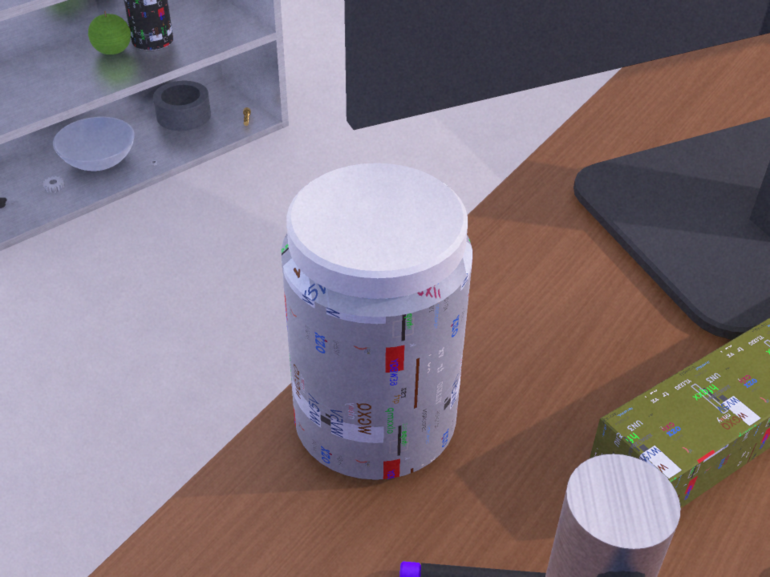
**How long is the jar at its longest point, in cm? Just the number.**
14.9

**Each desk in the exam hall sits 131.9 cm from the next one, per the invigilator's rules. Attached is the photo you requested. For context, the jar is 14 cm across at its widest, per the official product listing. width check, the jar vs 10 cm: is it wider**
yes

